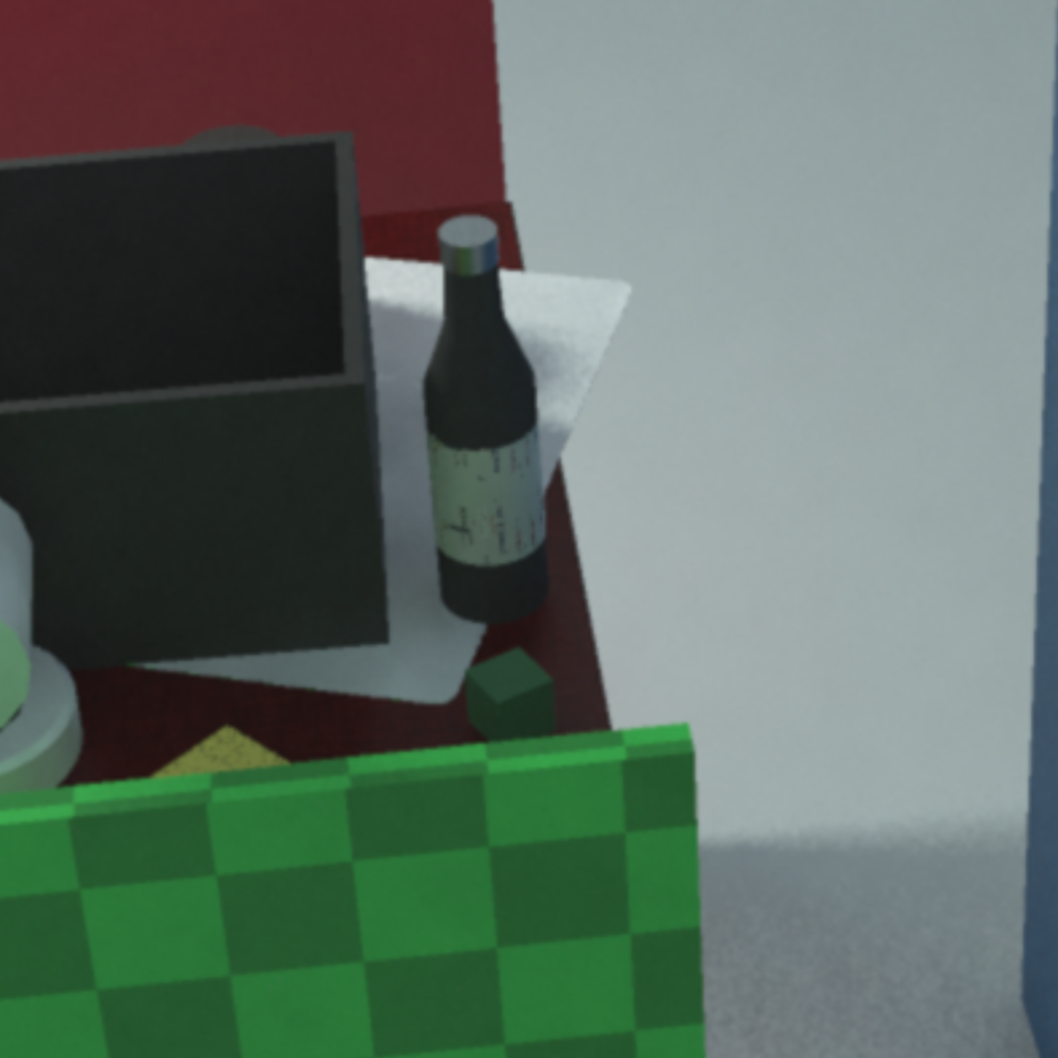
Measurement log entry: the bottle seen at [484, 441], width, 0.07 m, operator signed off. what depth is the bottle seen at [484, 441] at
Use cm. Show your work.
Real size = 7.0 cm (your figure)
Endpoints: (425, 423), (534, 415)
Size in the image = √((534 − 425)² + (423 − 415)²) = 109 px
Focal length ≈ 3580 px
Distance = focal length × real size / size in the image = 3580 × 7.0 / 109 = 229.9 cm
